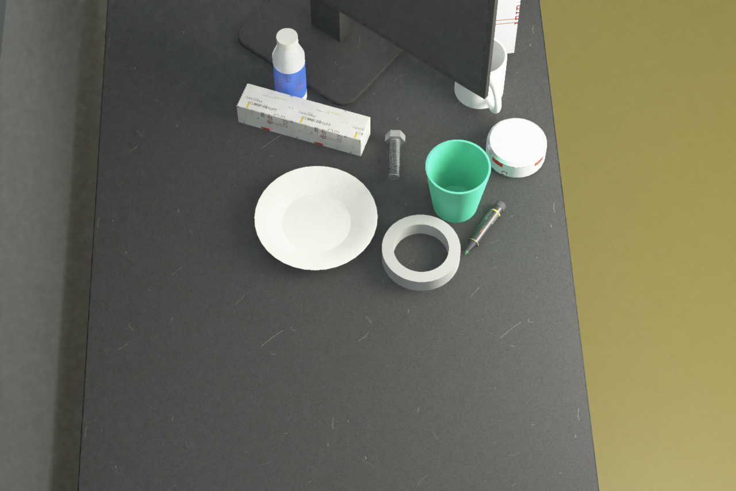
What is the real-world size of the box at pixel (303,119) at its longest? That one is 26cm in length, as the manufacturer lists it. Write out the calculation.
Actual span = 26.0 cm (your figure)
So the length is 26.0 cm.
